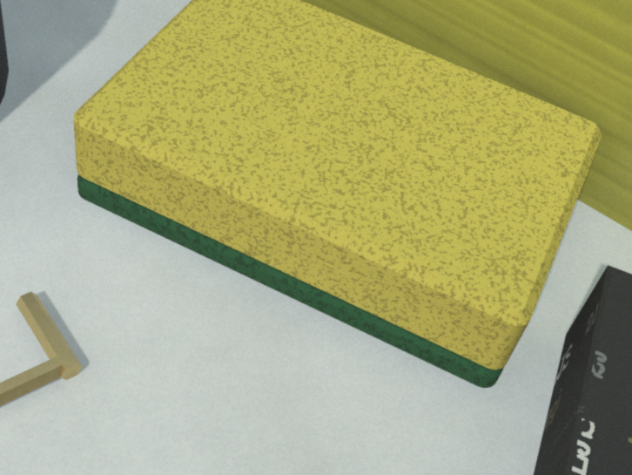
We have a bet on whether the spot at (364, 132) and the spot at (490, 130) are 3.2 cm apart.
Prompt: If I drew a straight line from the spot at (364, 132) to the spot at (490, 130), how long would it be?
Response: roughly 2.9 cm

